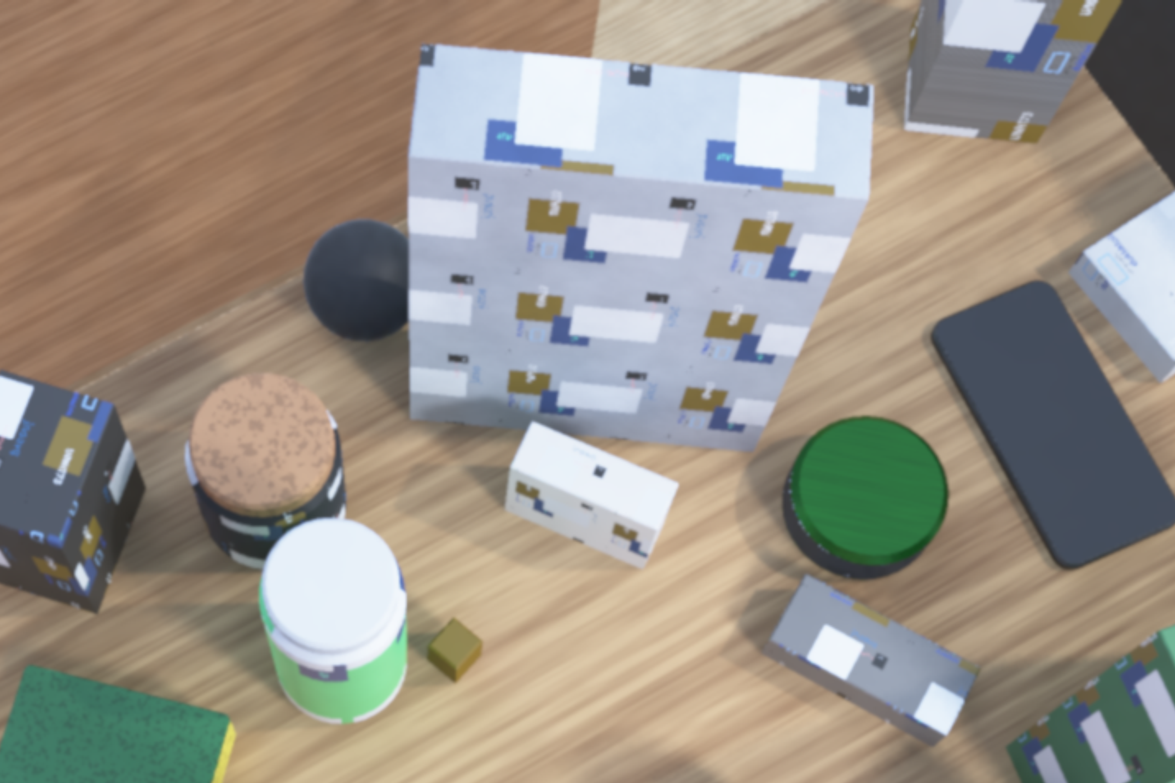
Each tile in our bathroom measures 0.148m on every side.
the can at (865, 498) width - 0.083m
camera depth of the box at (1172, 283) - 1.098m
